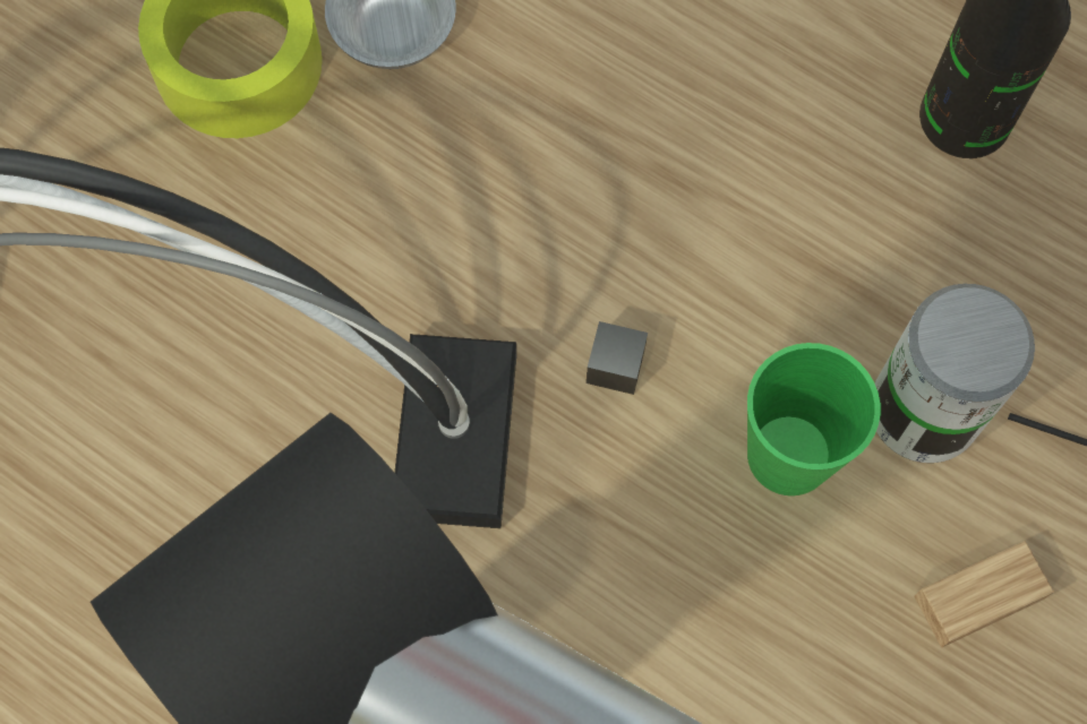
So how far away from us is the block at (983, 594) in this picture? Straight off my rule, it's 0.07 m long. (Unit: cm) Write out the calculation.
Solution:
True span = 7.0 cm (your figure)
Opposite edges: (926, 620), (1040, 566)
Apparent span = sqrt((1040 - 926)^2 + (620 - 566)^2) = 126 px
Focal length ≈ 1730 px
Distance from the camera = focal length * true span / apparent span = 1730 * 7.0 / 126 = 96.1 cm
